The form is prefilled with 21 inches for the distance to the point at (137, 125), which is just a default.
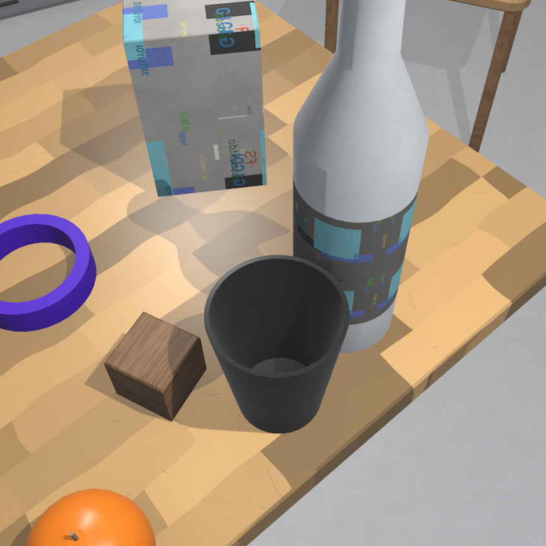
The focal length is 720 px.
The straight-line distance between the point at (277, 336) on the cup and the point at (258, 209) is 5.8 inches.
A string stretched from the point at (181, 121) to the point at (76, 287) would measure 6 inches.
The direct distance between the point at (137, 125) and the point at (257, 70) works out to 7.5 inches.
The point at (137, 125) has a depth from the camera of 26.8 inches.
